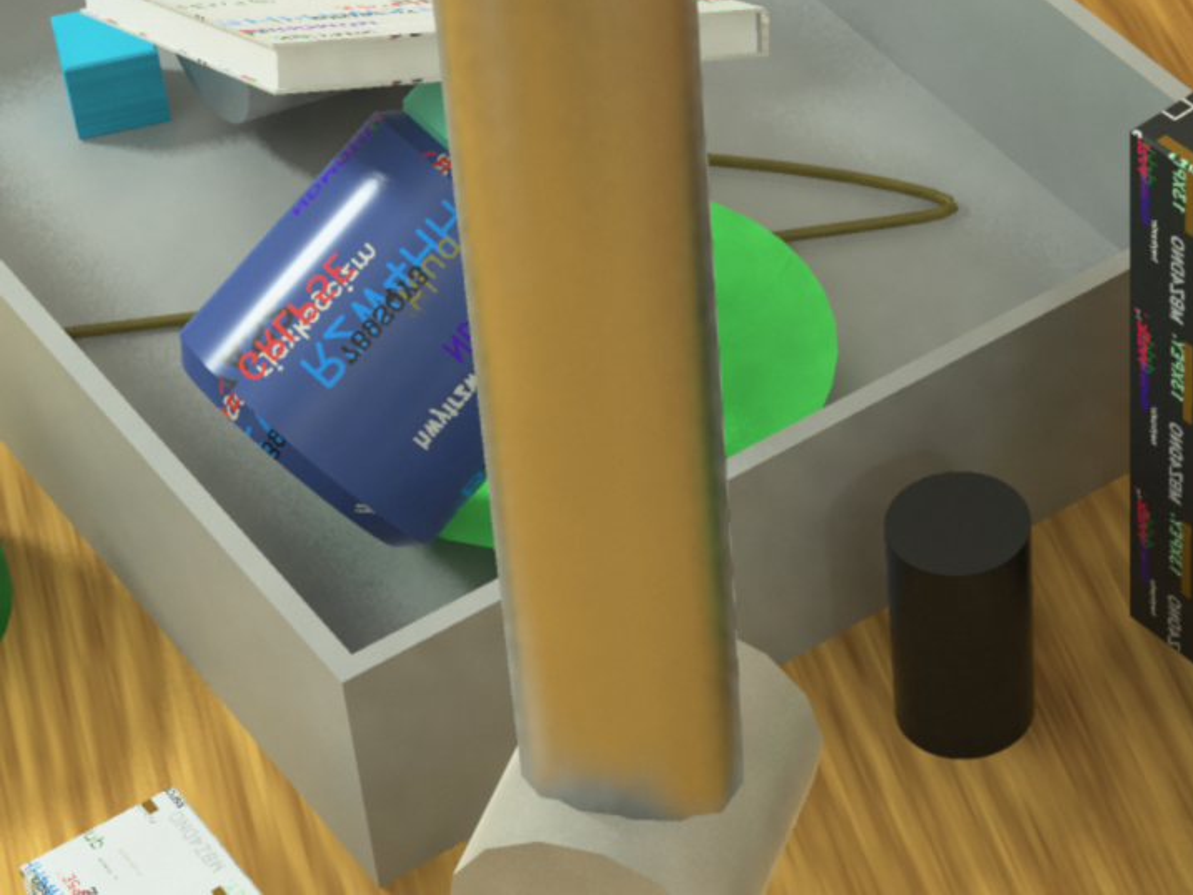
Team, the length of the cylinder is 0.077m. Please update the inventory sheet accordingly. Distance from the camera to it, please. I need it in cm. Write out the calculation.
Physical span ≈ 7.7 cm (from the question)
Endpoints: (955, 471), (965, 759)
Apparent span = √((965 − 955)² + (759 − 471)²) = 288 px
Focal length ≈ 4140 px
Distance from the camera = focal length × physical span / apparent span = 4140 × 7.7 / 288 = 110.7 cm
